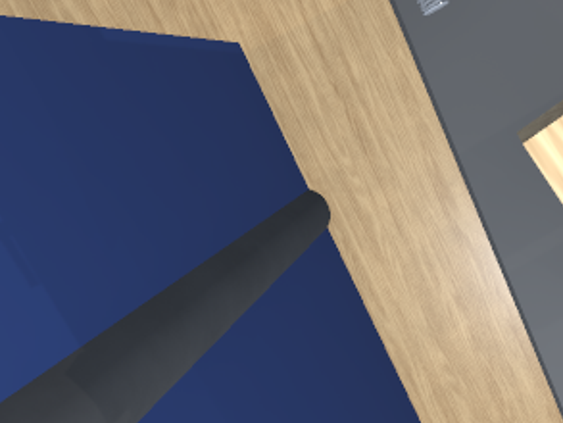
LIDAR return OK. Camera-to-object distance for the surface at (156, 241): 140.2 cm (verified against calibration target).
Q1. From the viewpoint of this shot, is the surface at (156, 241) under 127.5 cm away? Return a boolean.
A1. False

